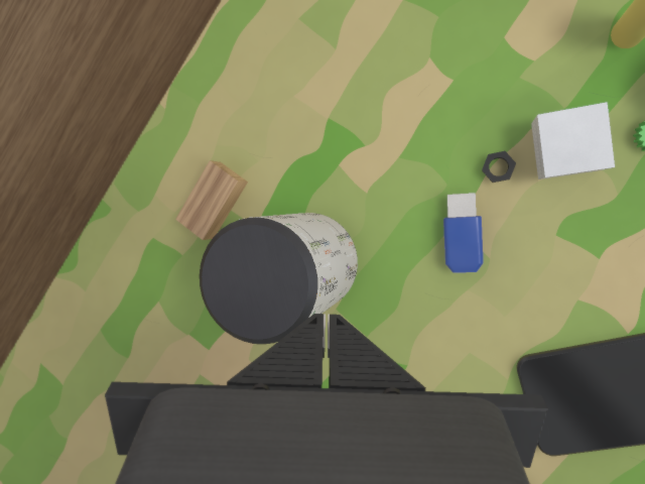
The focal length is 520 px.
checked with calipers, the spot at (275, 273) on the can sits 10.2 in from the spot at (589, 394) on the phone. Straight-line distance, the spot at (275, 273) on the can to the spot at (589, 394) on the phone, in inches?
10.2
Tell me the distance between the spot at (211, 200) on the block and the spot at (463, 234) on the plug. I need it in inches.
8.6
